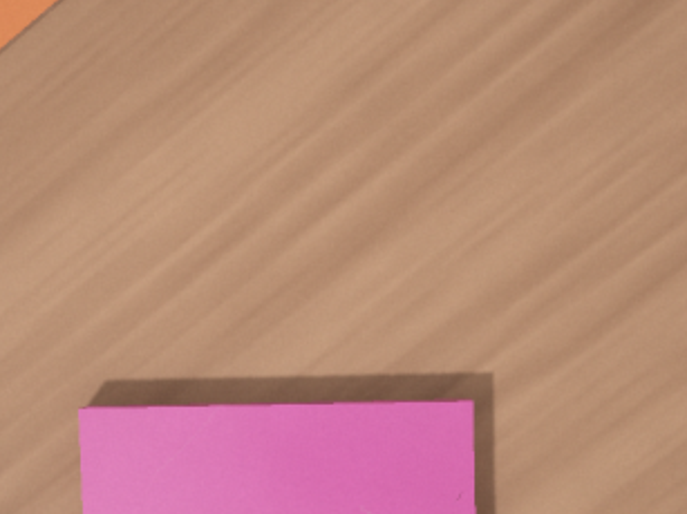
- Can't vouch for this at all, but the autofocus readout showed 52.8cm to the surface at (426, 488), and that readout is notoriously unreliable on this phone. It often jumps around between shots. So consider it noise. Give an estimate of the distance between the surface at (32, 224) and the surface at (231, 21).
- Roughly 5.5cm.
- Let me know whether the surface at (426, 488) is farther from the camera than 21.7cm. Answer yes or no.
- No.
